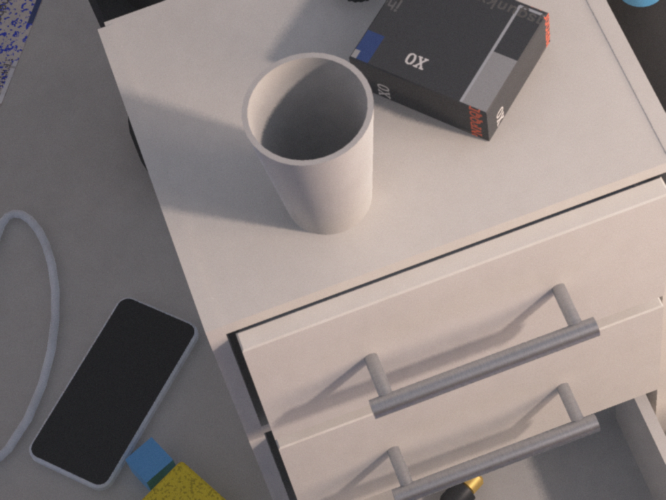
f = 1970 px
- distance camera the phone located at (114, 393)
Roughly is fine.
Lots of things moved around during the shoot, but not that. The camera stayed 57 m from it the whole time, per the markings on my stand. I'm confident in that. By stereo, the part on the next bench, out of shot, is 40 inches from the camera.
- Roughly 57 inches. The 57 m figure must have the wrong number or unit.
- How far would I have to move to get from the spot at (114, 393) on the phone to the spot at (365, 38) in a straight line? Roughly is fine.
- 19 inches
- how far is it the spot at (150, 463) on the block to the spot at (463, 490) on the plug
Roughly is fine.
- 9 inches
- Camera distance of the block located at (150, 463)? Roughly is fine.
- 55 inches
